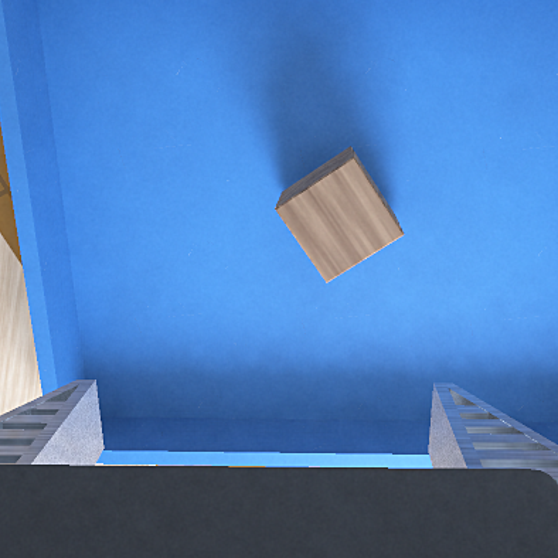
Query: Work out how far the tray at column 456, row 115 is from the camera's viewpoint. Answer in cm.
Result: roughly 24.3 cm
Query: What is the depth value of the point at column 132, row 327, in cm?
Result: roughly 28.9 cm
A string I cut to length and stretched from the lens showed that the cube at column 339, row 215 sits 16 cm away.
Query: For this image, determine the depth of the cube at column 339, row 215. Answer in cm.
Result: 16 cm
